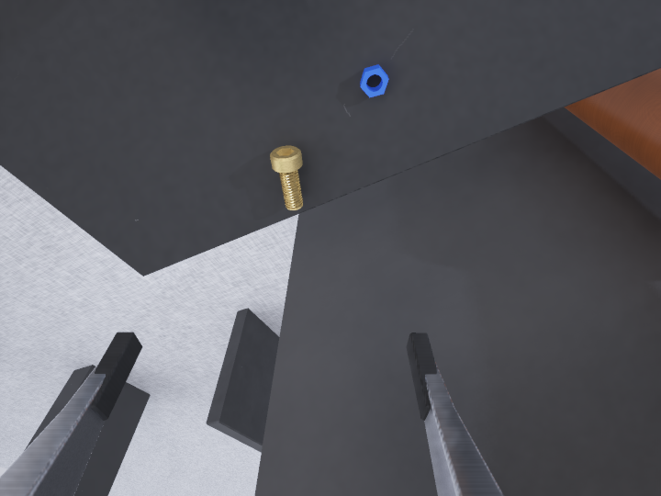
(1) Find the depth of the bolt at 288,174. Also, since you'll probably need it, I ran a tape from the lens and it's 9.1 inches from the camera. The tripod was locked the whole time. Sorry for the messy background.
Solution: 9.1 inches
